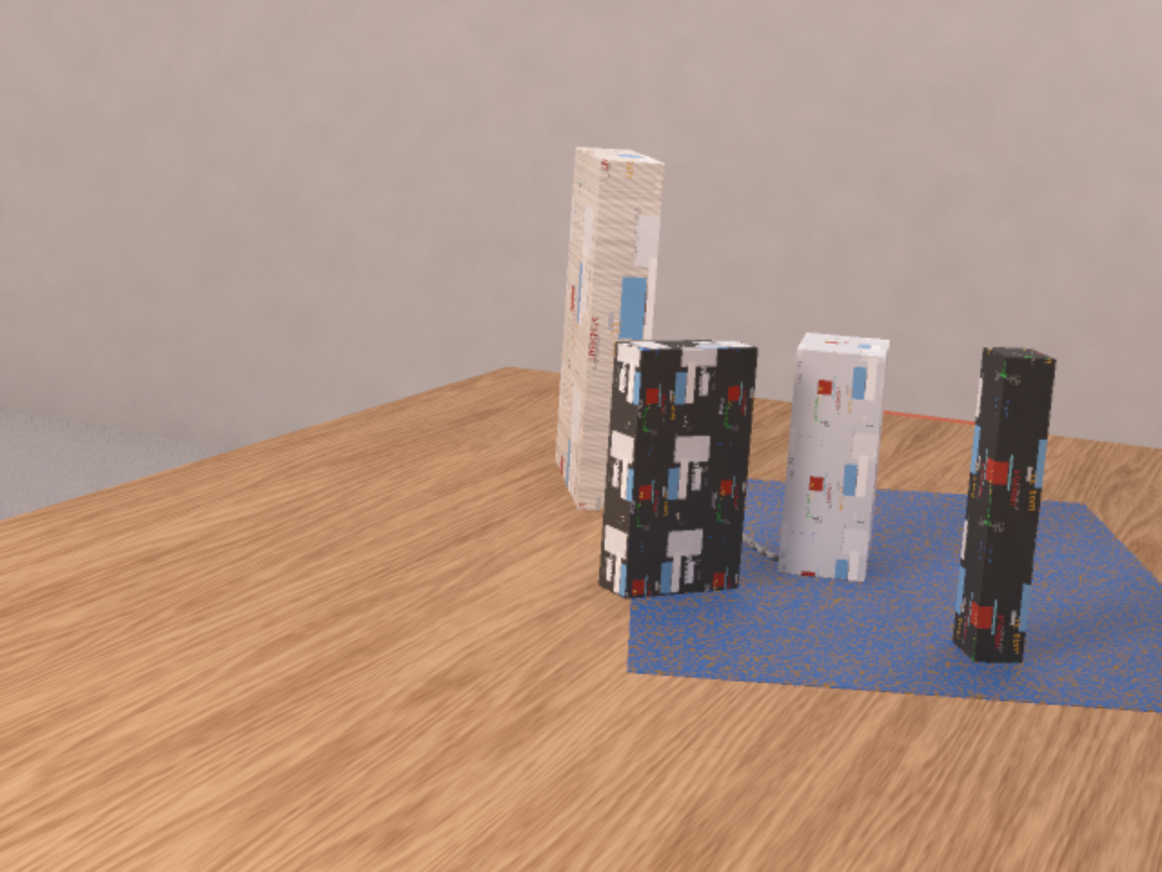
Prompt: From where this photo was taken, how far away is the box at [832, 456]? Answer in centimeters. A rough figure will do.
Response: 145 centimetres

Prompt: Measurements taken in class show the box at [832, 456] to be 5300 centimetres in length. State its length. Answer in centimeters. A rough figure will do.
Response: It looks closer to 18 centimetres, so I'd double-check that 5300 centimetres.

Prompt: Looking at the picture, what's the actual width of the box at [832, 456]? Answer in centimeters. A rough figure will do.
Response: 7 centimetres

